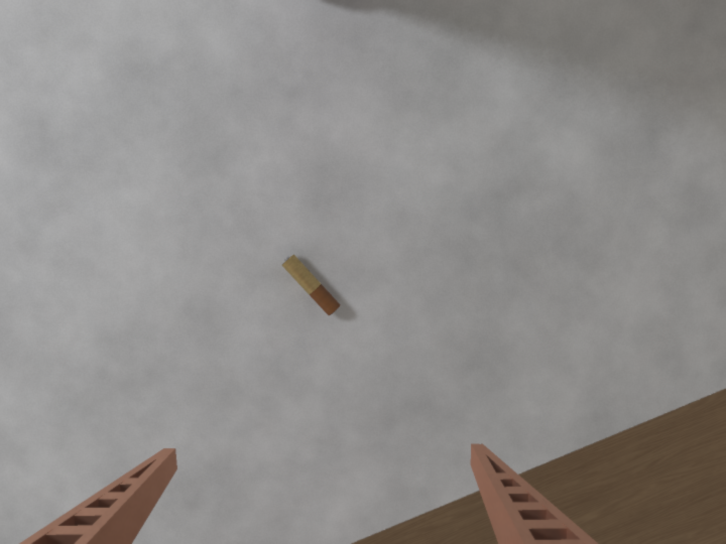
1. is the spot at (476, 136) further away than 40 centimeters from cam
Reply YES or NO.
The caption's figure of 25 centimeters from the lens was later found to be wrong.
NO
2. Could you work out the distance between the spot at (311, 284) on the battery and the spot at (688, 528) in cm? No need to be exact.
~150 centimeters
